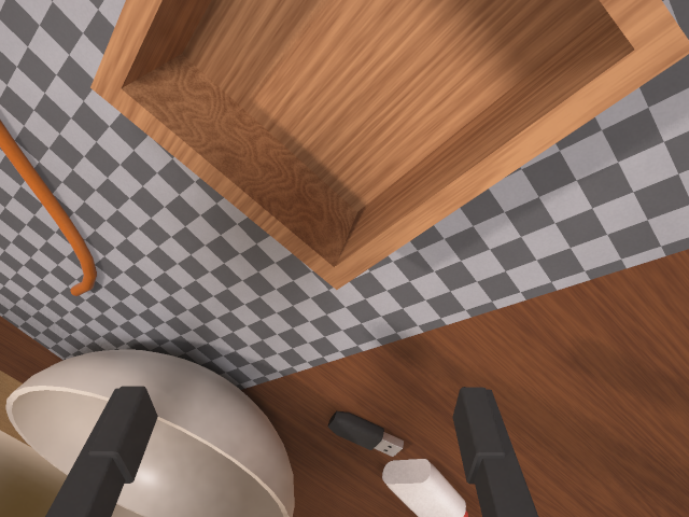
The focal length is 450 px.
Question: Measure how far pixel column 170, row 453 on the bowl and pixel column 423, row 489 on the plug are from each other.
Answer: About 162 millimetres.

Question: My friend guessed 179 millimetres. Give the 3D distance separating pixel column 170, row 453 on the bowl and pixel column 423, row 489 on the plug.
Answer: About 162 millimetres.

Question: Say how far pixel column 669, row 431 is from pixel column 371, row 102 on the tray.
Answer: About 172 millimetres.

